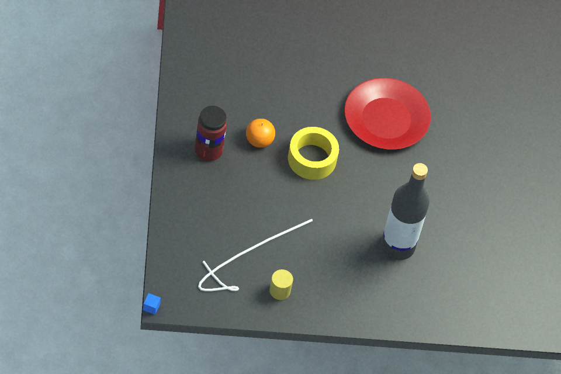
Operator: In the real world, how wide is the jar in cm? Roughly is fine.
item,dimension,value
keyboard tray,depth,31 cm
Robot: Around 6 cm
